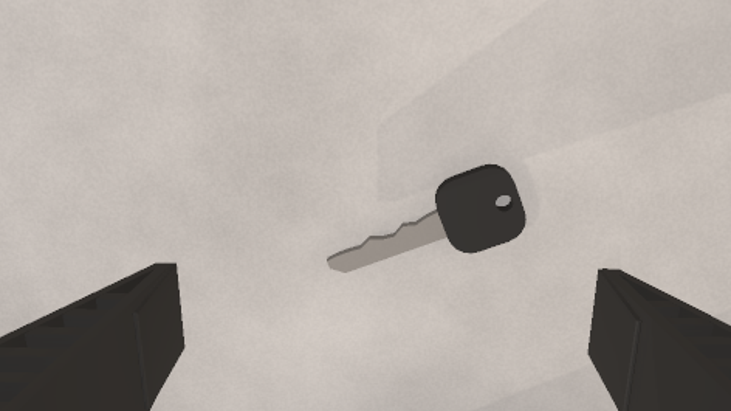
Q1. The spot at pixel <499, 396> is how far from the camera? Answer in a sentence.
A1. The range from the camera to the spot at pixel <499, 396> is 16.4 cm.

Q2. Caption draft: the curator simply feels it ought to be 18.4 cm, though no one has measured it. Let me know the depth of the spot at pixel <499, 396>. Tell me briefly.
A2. The spot at pixel <499, 396> sits 16.4 cm from the camera.

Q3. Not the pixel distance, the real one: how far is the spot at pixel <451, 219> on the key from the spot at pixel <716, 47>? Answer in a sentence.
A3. The distance from the spot at pixel <451, 219> on the key to the spot at pixel <716, 47> is 6.8 cm.

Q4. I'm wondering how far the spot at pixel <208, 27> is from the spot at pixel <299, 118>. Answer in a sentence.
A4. Taking depth into account, the spot at pixel <299, 118> and the spot at pixel <208, 27> are 2.8 cm apart.

